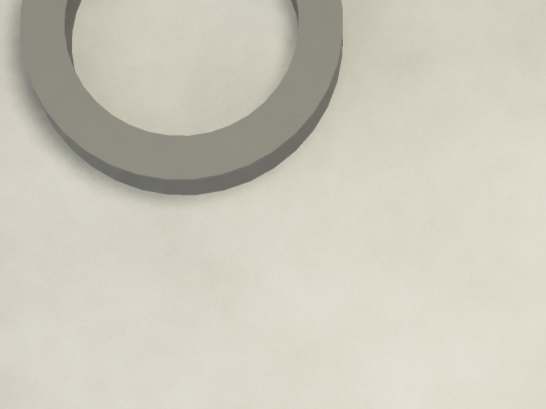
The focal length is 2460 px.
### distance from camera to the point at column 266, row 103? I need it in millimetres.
791 millimetres

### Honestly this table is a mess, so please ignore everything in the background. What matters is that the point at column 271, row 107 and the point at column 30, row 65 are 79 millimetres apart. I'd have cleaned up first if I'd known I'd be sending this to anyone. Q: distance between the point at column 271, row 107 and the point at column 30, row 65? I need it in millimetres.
79 millimetres

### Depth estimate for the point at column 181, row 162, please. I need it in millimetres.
789 millimetres

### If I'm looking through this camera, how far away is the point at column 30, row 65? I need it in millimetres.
797 millimetres

